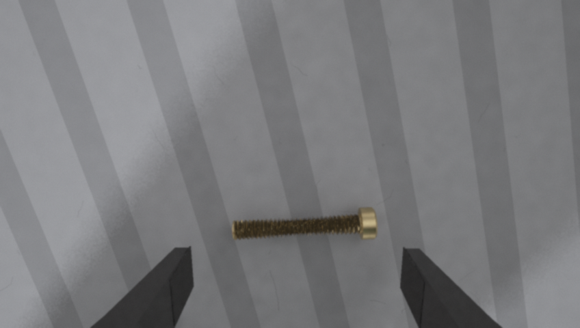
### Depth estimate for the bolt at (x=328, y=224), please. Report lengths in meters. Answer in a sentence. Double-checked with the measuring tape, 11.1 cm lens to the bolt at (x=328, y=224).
The bolt at (x=328, y=224) sits 0.111 m from the camera.

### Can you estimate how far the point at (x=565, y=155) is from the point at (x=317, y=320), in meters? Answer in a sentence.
The point at (x=317, y=320) and the point at (x=565, y=155) are 0.091 m apart.

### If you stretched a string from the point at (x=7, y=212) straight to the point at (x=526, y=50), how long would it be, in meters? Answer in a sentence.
The distance from the point at (x=7, y=212) to the point at (x=526, y=50) is 0.16 m.

